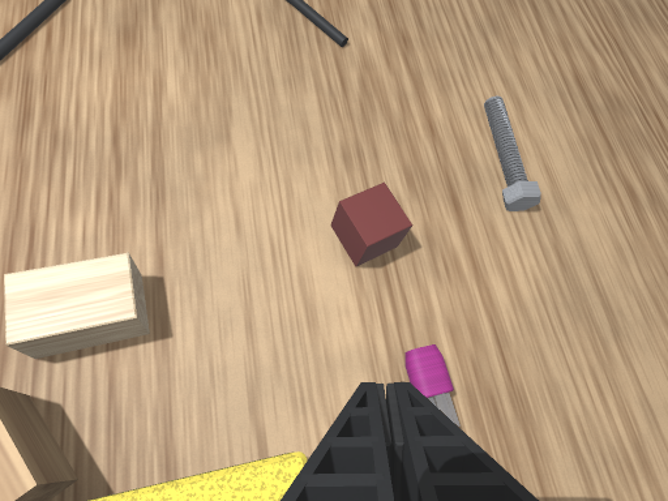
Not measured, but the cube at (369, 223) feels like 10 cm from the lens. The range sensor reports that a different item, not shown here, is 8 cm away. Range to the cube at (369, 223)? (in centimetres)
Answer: 21.9 cm, roughly.
